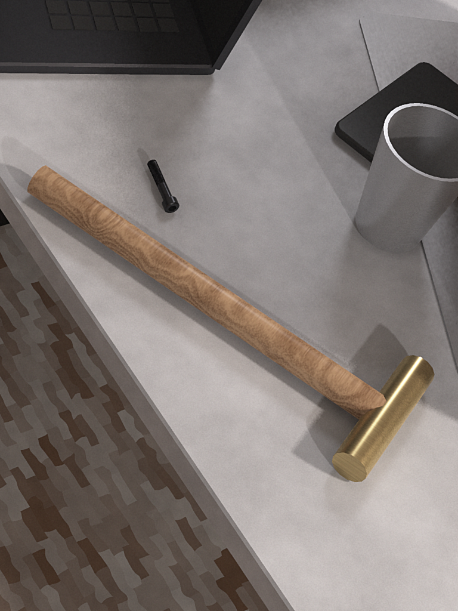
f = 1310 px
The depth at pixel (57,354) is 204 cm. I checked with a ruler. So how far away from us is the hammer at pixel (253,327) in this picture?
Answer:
About 105 cm.
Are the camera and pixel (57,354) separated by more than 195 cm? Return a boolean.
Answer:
True
